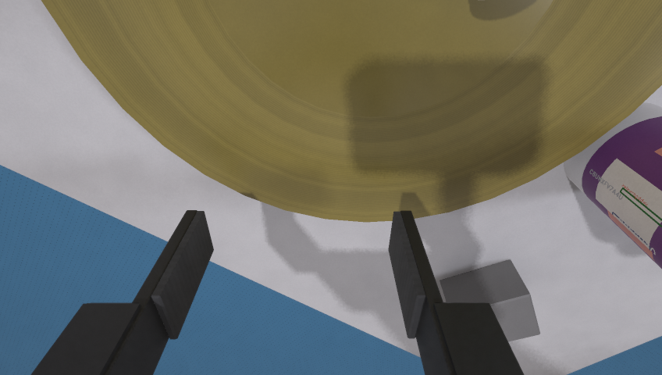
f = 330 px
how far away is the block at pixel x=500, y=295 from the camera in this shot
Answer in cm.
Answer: 18.9 cm
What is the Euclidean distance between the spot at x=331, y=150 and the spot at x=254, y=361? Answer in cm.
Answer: 233.2 cm
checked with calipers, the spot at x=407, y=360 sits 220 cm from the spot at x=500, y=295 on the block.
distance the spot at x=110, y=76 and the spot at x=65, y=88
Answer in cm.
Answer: 4 cm
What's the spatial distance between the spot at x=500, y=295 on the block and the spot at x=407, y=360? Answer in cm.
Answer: 220 cm
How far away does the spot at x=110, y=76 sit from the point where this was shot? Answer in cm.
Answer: 12.3 cm
